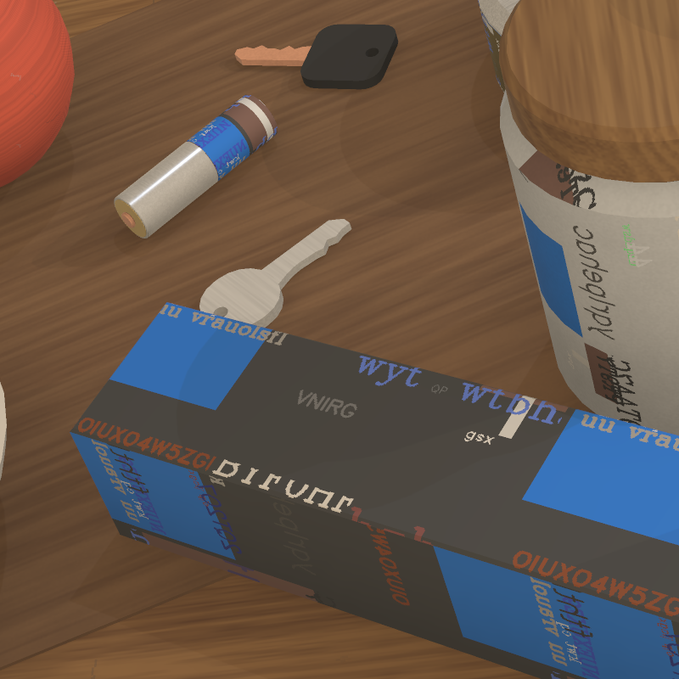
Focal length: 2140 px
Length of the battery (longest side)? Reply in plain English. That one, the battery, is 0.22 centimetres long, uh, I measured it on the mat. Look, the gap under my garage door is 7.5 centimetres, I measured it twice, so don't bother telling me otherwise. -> I think there's been a mix-up: it looks like 5.2 centimetres, not 0.22 centimetres.
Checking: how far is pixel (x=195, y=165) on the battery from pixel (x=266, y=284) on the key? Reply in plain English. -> My estimate is 4.8 centimetres.
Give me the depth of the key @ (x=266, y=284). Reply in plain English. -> About 56.5 centimetres from the camera.
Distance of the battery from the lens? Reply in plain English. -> Approximately 59.3 centimetres.
